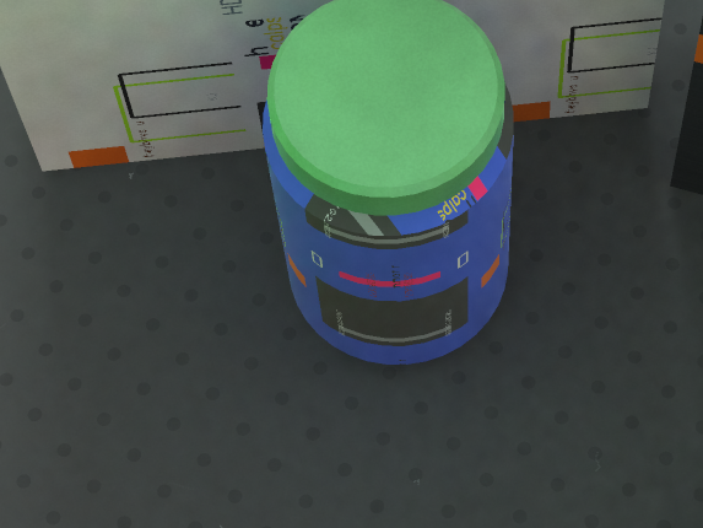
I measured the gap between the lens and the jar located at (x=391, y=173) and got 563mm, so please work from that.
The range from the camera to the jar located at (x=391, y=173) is 563mm.
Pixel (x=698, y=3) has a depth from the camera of 719mm.
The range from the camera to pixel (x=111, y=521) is 655mm.
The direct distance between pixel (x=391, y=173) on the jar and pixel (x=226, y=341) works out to 133mm.
